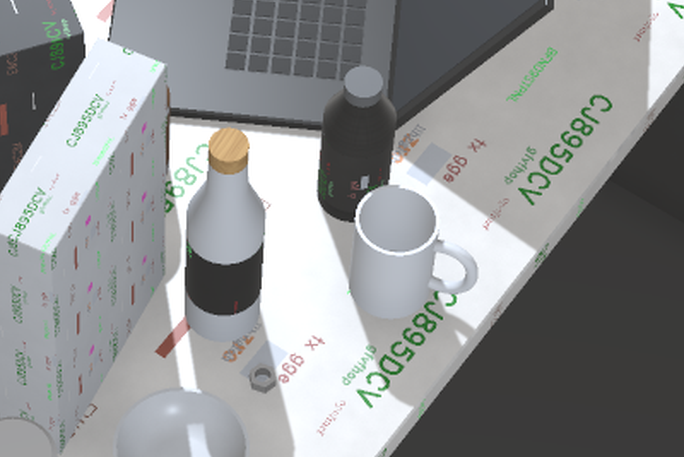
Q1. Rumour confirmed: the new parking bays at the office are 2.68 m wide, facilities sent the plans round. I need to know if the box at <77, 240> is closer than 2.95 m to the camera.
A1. Yes

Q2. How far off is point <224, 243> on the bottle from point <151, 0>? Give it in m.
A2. 0.35 m

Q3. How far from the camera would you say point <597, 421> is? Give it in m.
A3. 3.29 m

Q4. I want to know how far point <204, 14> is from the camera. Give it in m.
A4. 2.55 m

